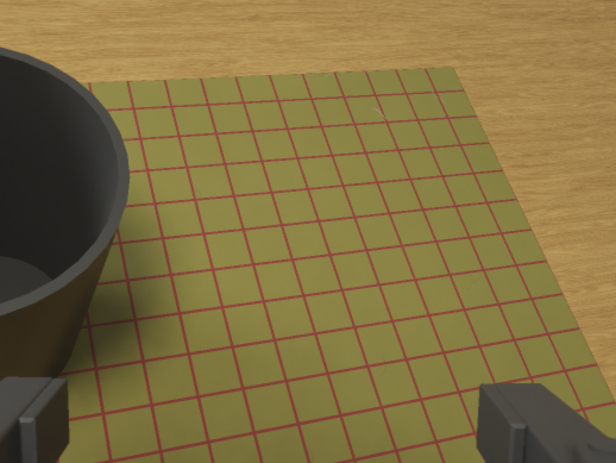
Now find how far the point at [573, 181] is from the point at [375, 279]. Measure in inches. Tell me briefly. Straight line: 47.7 inches.
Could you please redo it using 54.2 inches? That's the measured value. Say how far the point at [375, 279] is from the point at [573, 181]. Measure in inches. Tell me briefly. Straight line: 54.2 inches.
